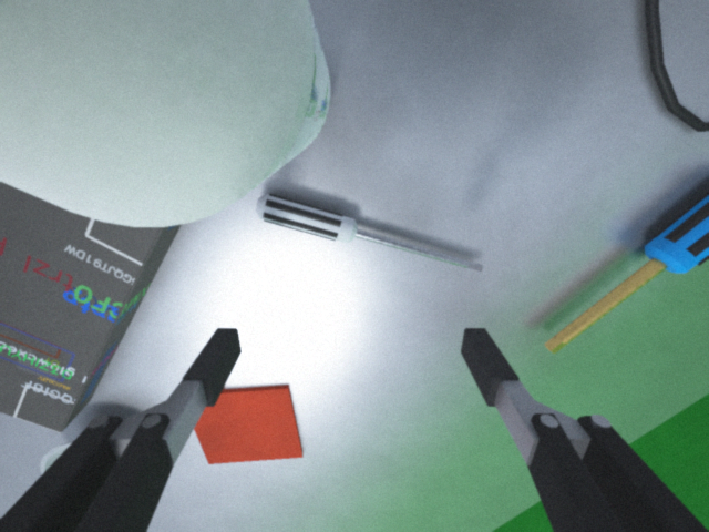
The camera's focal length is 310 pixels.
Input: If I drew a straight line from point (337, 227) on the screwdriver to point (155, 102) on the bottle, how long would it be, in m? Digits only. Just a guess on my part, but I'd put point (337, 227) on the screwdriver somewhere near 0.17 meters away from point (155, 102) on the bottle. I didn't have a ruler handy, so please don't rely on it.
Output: 0.134
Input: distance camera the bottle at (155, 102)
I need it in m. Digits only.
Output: 0.038
